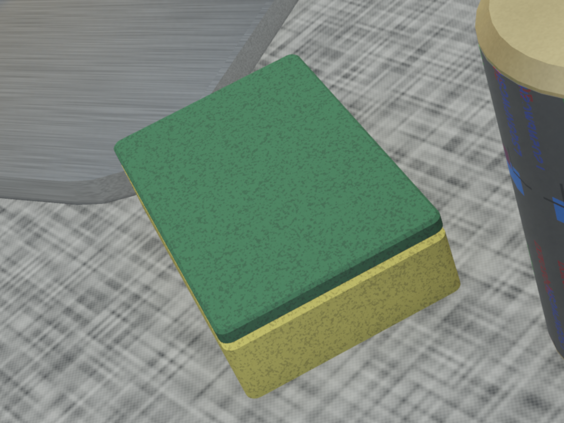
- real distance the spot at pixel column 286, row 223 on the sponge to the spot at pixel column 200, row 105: 7.8 centimeters
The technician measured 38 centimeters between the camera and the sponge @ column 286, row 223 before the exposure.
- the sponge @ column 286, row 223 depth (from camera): 38 centimeters
